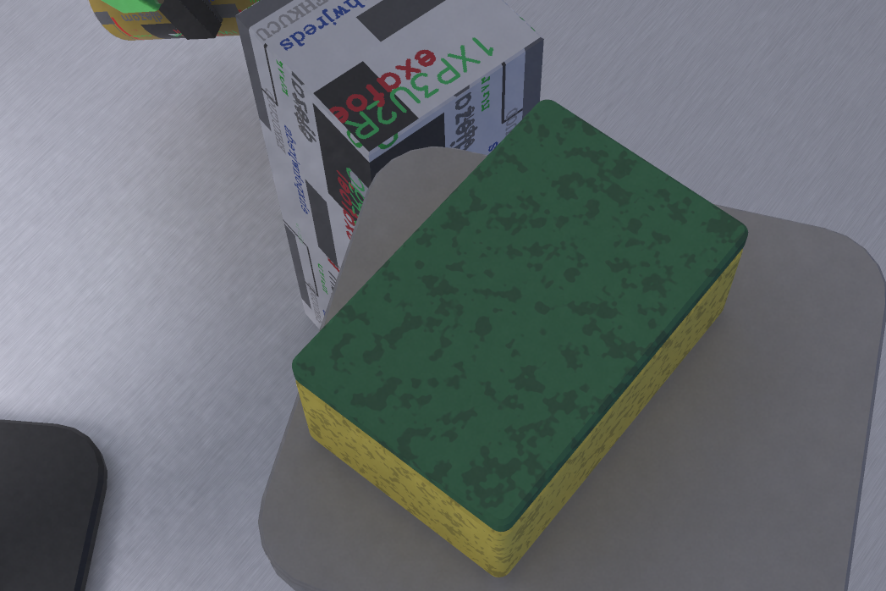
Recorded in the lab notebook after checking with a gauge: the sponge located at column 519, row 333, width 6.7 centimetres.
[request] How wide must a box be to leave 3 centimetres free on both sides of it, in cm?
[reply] 12.7
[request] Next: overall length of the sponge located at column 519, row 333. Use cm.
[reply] 9.8
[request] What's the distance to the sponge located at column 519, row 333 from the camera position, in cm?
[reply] 30.8
